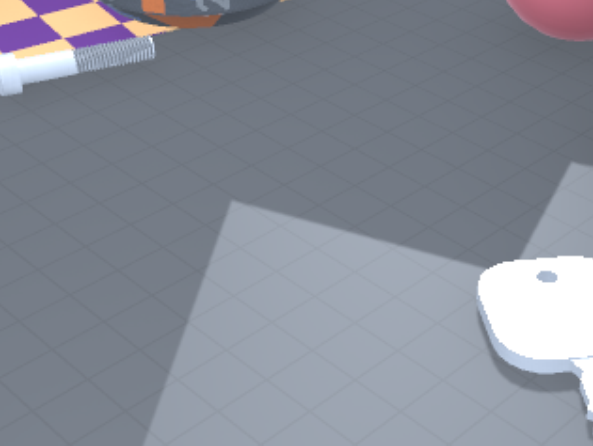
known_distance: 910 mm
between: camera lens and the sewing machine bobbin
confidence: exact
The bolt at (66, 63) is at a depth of 267 mm.
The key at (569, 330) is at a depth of 192 mm.
